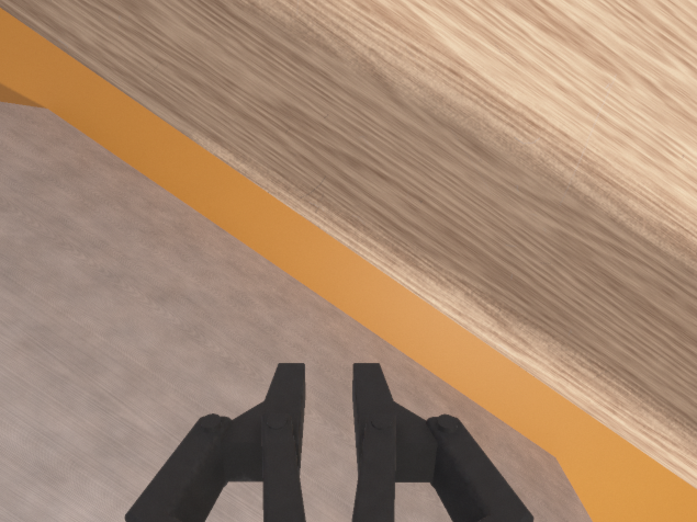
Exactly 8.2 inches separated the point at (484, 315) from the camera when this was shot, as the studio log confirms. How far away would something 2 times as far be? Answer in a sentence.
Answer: Going by the figure you gave, it's 16.4 inches.
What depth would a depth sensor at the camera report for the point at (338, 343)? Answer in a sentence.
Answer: The distance between the lens and the point at (338, 343) is 29.9 inches.
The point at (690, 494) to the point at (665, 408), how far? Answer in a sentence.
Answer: Going straight from the point at (690, 494) to the point at (665, 408) covers 39.2 inches.
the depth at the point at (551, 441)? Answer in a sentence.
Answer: Along the camera's viewing axis, the point at (551, 441) is 36.9 inches out.
